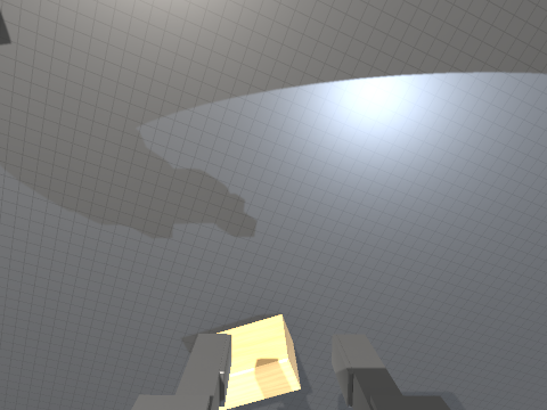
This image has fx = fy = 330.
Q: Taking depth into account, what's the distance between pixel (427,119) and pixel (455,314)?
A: About 194 mm.
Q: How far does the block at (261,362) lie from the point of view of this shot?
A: 257 mm from the camera.
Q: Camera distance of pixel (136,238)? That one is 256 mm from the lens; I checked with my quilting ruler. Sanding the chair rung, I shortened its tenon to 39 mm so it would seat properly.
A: The answer is 256 mm.
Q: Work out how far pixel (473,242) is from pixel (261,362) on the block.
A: Straight line: 203 mm.
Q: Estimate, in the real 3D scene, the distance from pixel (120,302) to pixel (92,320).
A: Straight line: 33 mm.
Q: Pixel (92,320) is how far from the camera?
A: Depth: 285 mm.
